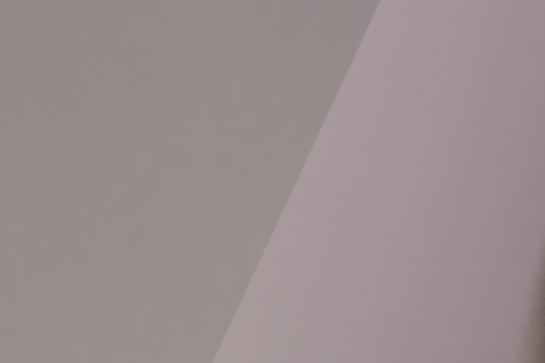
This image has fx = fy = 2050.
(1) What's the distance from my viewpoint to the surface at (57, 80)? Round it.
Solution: 40 centimeters
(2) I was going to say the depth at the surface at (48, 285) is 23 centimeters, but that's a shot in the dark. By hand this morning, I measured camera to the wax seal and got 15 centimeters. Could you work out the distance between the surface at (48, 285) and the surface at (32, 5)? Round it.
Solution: 7 centimeters
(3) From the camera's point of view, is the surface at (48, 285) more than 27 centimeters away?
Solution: Yes
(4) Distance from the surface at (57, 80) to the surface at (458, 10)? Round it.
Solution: 12 centimeters
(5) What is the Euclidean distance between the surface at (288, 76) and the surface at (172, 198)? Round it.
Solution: 3 centimeters
